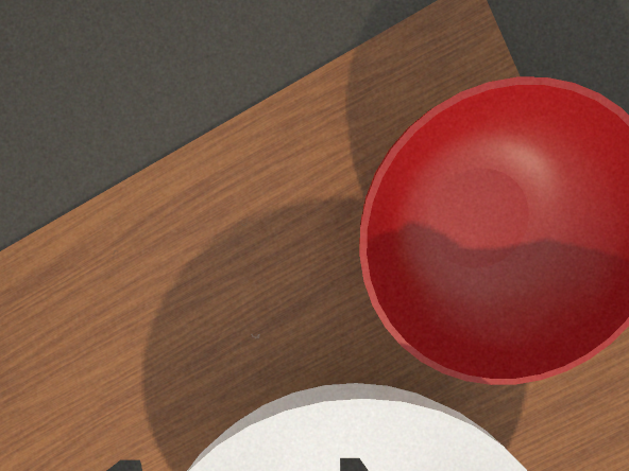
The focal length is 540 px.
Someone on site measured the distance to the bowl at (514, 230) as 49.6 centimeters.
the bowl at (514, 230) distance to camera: 49.6 centimeters.
